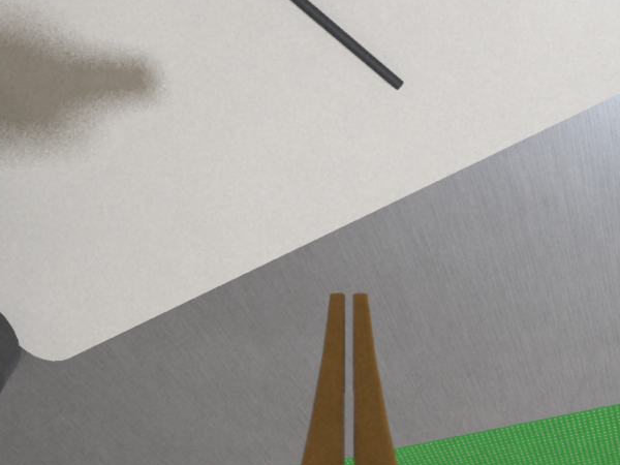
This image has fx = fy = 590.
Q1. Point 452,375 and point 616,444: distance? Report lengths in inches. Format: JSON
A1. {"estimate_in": 55.9}

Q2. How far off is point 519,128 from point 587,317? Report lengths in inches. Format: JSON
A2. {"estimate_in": 4.3}

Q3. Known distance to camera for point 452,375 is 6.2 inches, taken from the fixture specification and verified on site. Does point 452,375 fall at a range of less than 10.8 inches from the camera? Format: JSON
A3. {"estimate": true}

